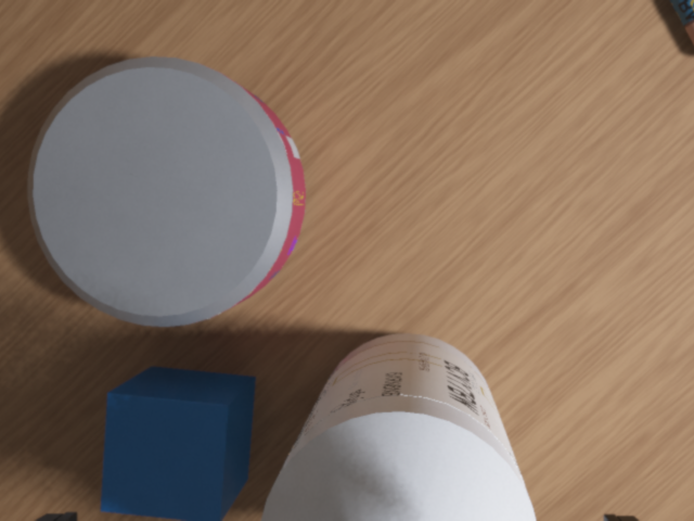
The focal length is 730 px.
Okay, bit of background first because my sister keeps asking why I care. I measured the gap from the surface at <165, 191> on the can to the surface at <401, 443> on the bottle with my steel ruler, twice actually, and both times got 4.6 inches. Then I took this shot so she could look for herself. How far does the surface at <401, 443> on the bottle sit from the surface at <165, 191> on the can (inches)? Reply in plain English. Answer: Straight-line distance, the surface at <165, 191> on the can to the surface at <401, 443> on the bottle: 4.6 inches.
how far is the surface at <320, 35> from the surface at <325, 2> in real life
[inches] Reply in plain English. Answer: The 3D distance between the surface at <325, 2> and the surface at <320, 35> comes to 0.4 inches.
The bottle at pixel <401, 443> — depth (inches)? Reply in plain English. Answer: The range from the camera to the bottle at pixel <401, 443> is 6.1 inches.
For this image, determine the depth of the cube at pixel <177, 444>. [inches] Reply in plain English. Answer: In camera coordinates, the cube at pixel <177, 444> has a depth of 9.1 inches.
